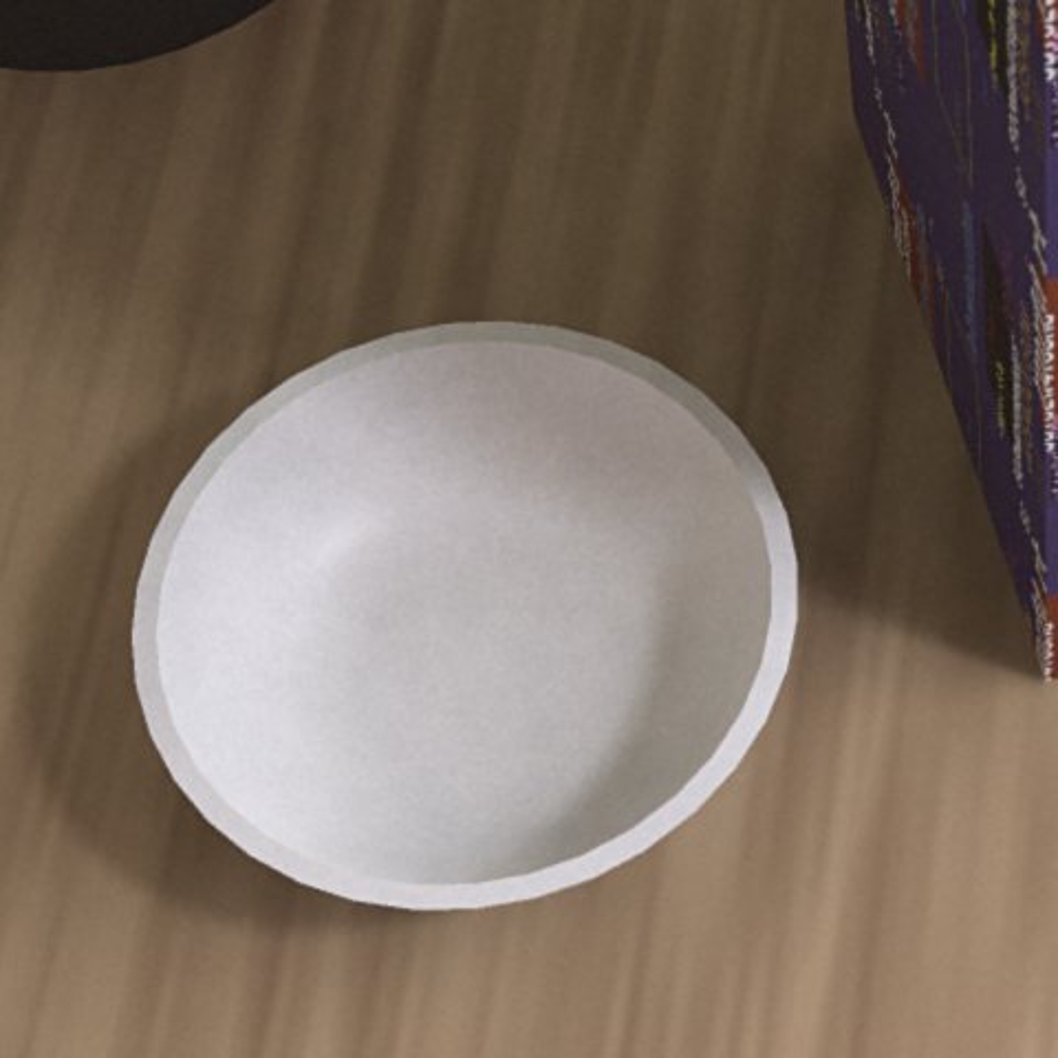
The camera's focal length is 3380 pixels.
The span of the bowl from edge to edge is 8 centimeters.
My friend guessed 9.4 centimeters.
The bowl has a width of 8 centimeters.
